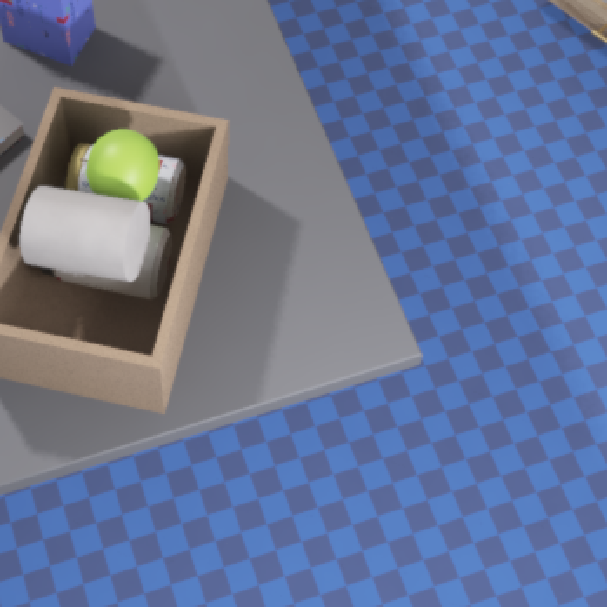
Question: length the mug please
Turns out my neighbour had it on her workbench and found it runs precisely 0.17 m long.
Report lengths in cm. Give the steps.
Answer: True size = 17.0 cm (given)
Answer: 17.0 cm
